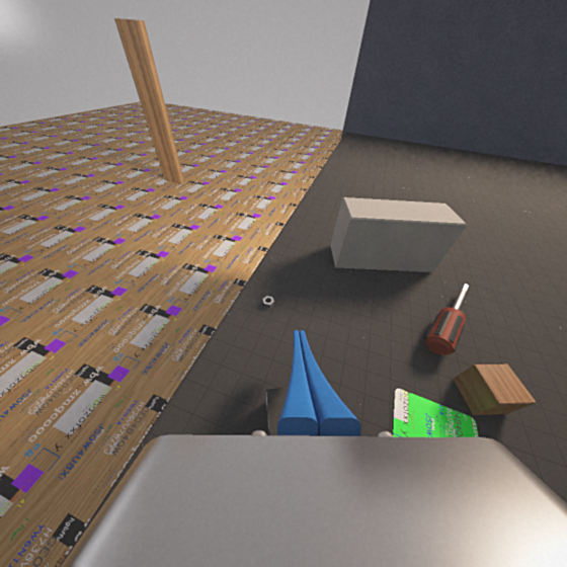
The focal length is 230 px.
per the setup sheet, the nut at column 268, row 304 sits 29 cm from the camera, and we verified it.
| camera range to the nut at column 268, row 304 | 29 cm. |
